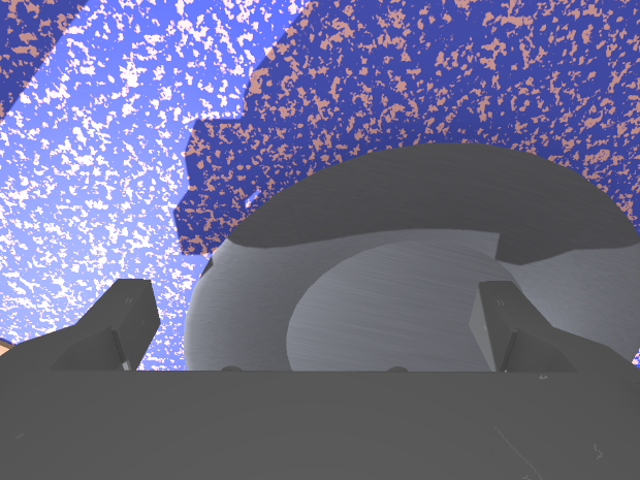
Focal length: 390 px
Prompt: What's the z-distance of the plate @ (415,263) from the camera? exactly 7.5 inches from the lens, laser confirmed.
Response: The depth is 7.5 inches.

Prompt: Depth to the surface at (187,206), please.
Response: Depth: 7 inches.

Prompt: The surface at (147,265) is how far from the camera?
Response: It's 7.6 inches away.

